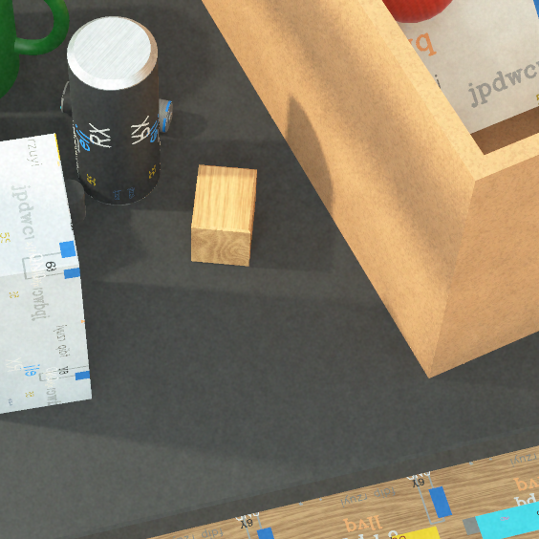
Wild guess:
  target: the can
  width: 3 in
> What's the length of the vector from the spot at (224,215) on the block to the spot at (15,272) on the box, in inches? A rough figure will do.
about 8 in
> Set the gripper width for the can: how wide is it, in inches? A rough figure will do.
about 2 in
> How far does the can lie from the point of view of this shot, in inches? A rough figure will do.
about 45 in
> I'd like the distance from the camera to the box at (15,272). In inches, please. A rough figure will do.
about 41 in
